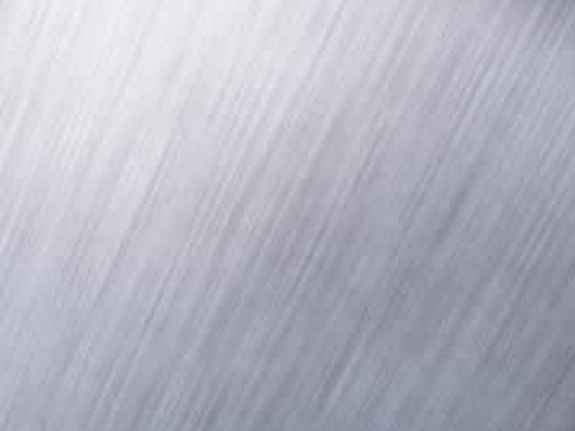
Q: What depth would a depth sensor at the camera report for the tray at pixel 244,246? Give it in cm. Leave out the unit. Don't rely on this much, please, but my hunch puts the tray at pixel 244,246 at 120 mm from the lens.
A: 14.5
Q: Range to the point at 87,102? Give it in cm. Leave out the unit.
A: 13.9
